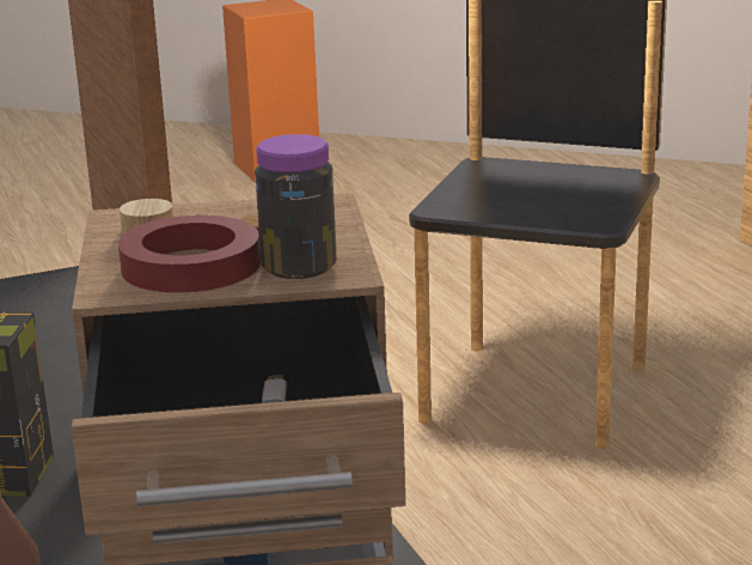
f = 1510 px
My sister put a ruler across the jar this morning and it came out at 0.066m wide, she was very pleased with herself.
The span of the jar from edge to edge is 0.066m.
